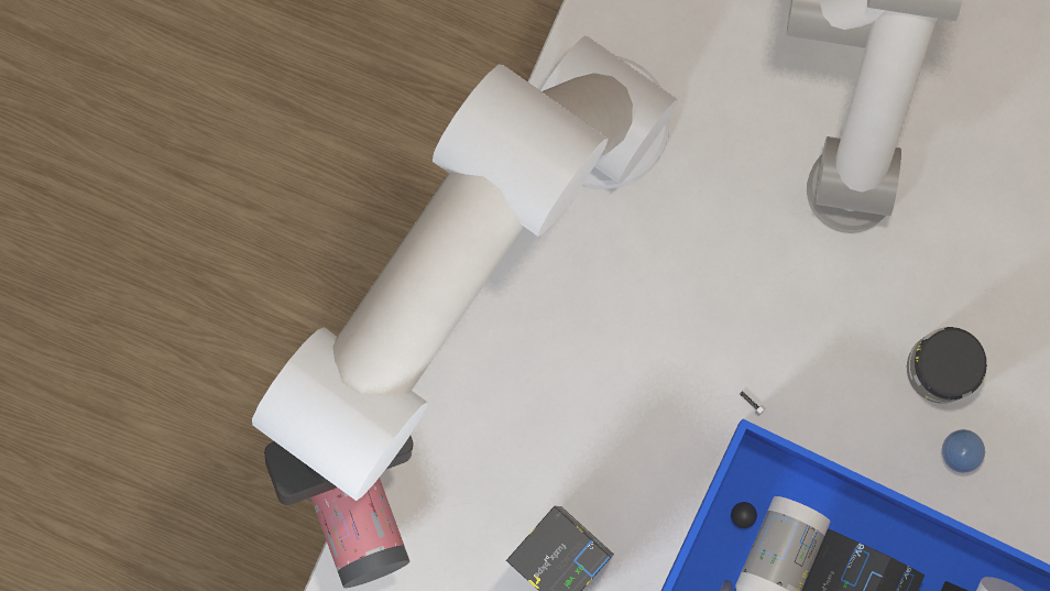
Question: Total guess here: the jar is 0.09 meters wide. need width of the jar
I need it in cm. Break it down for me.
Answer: Depth ≈ 239.1 cm
Edges: (908, 377), (984, 352)
Size in pixels = sqrt((984 - 908)^2 + (377 - 352)^2) = 80 px
Focal length ≈ 2480 px
Real size = depth * size in pixels / focal length = 239.1 * 80 / 2480 = 7.7 cm
